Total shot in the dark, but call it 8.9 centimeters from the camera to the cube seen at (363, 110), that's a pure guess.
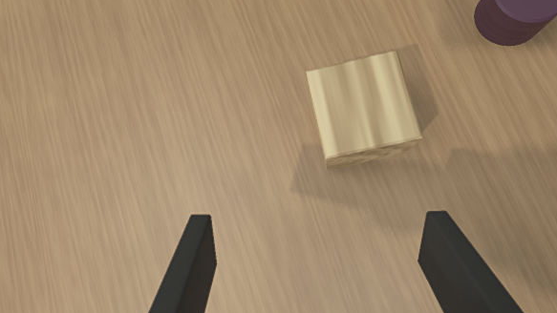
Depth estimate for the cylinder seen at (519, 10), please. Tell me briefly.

Depth: 14.8 centimeters.

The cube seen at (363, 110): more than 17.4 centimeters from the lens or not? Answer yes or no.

no

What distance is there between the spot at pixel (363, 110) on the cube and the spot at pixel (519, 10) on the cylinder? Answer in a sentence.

It comes to 8.6 centimeters.

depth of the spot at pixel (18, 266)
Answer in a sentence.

It's 18.9 centimeters away.

